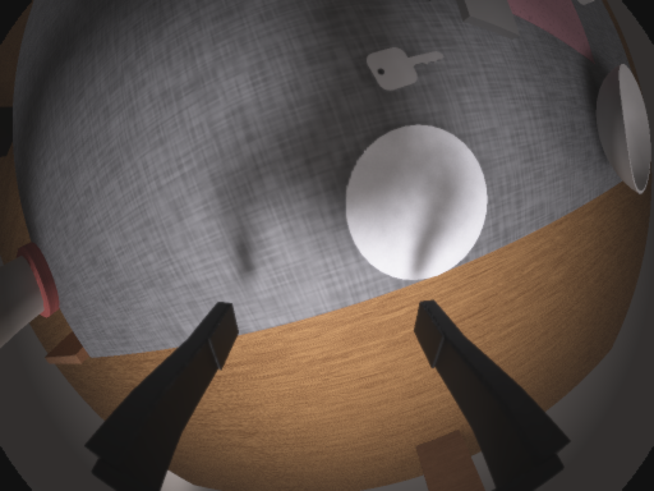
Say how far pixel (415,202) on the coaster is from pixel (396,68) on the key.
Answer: 7.5 centimetres or so.
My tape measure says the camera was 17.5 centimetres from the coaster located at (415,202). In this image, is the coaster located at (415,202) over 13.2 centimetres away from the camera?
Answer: yes
